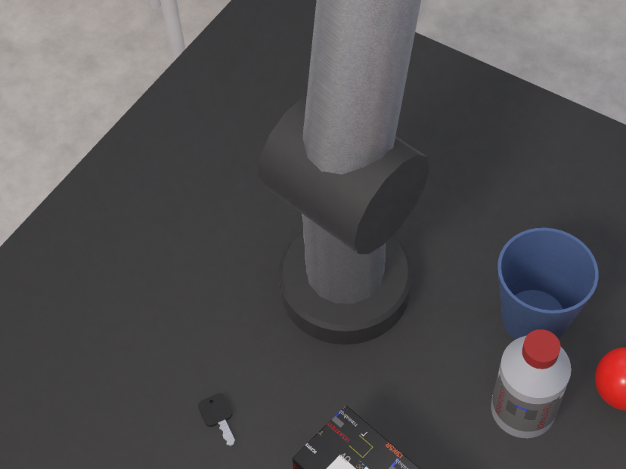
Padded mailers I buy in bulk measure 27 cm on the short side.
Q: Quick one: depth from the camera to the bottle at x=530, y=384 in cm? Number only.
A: 92.1
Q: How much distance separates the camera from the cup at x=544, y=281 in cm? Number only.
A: 106.2
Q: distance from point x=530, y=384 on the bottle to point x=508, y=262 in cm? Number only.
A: 14.1
